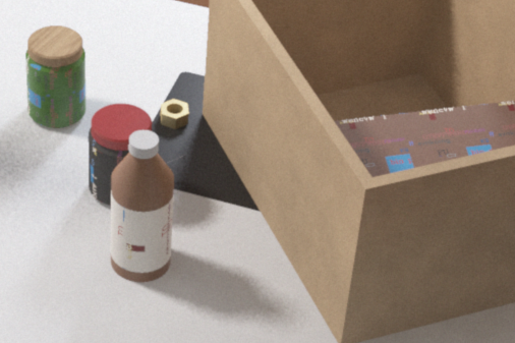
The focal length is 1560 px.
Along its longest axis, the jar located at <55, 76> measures 0.12 metres.
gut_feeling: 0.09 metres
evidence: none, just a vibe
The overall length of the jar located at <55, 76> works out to 0.12 metres.
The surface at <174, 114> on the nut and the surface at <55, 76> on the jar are 0.15 metres apart.
